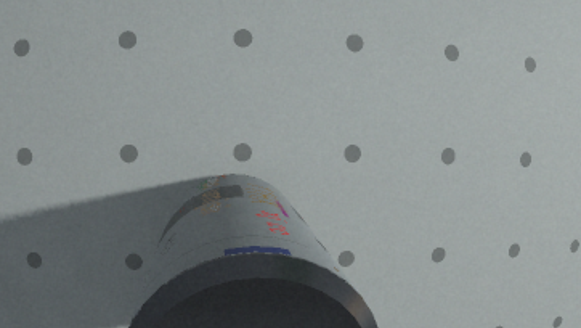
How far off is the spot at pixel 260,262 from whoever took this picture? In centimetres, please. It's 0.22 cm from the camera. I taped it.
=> Roughly 9.6 cm. The 0.22 cm figure must have the wrong number or unit.
